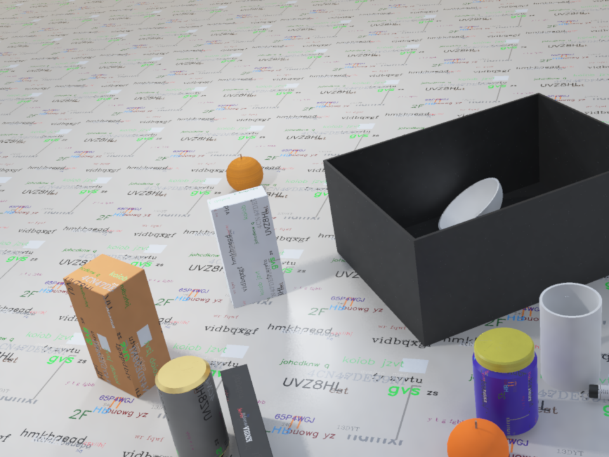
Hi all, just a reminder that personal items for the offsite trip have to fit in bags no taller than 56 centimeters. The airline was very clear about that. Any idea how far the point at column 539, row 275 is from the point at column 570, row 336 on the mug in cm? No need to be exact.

19 centimeters

